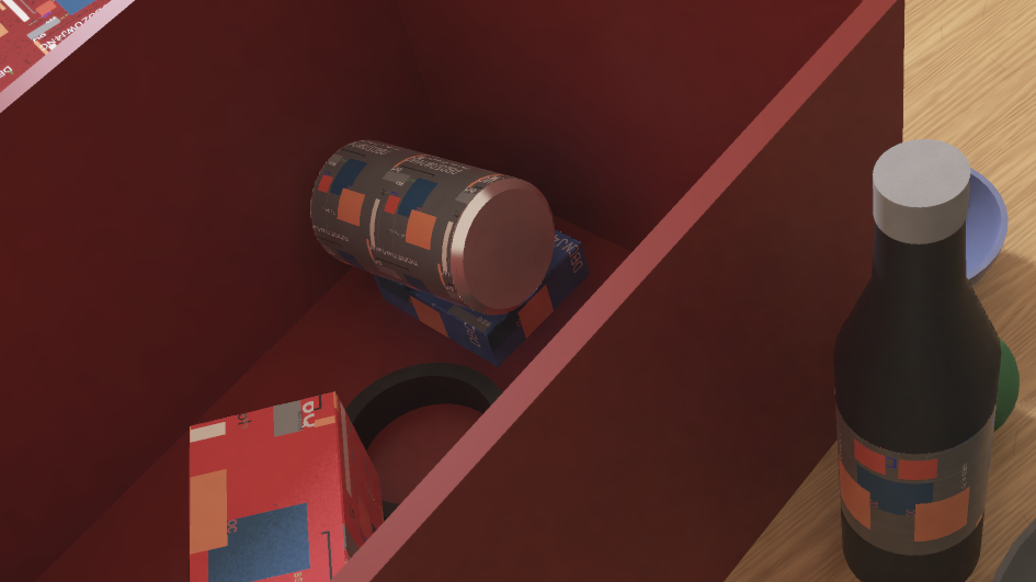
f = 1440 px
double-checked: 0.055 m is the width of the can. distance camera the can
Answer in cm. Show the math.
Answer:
True span: about 5.5 cm (your figure)
Opposite edges: (414, 288), (449, 160)
Span in pixels = sqrt((449 - 414)^2 + (288 - 160)^2) = 133 px
Depth = focal length * true span / span in pixels = 1440 * 5.5 / 133 = 59.5 cm
